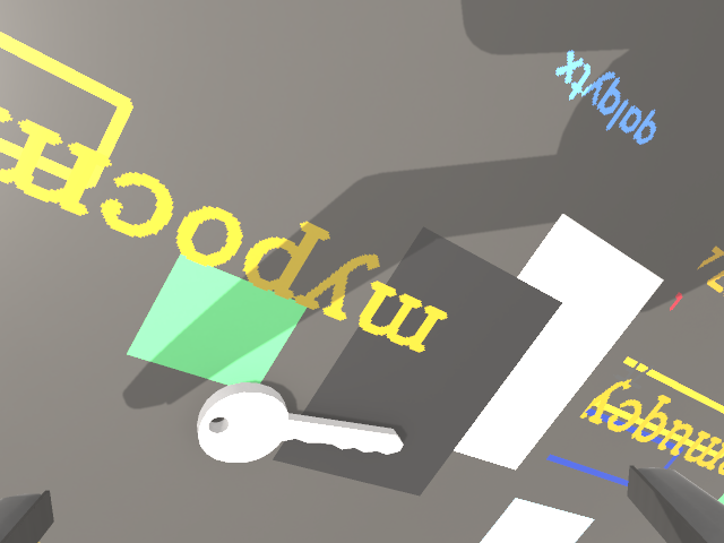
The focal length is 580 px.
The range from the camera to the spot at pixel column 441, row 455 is 5.7 in.
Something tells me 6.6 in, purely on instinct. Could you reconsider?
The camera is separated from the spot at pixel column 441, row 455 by 5.7 in.
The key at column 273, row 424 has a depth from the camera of 4.7 in.
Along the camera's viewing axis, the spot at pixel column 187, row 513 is 5 in out.
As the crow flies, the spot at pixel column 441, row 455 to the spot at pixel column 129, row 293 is 3.4 in.
